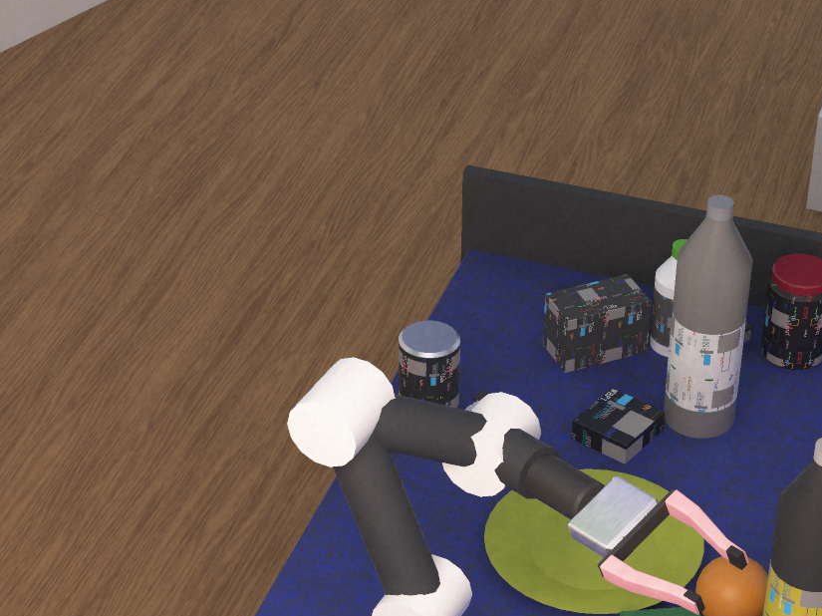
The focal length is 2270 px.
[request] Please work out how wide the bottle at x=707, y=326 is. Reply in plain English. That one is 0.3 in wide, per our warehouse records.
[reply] I think there's been a mix-up: it looks like 0.3 feet, not 0.3 in.
